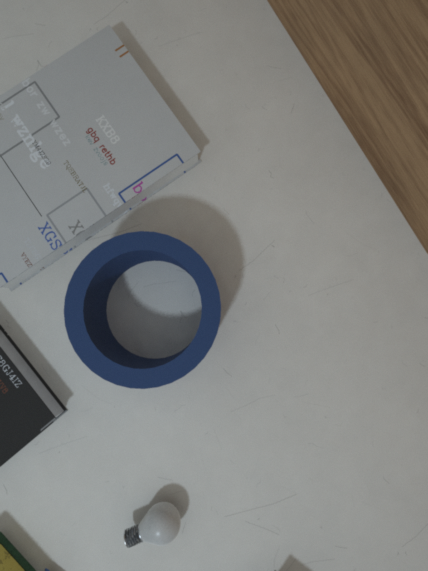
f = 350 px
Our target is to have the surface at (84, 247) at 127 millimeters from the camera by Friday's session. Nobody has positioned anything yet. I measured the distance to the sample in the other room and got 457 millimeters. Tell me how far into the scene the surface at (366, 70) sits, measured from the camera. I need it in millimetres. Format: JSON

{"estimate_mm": 230}

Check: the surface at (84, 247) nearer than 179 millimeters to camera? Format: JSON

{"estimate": false}

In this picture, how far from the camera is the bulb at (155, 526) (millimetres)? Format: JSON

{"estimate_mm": 234}

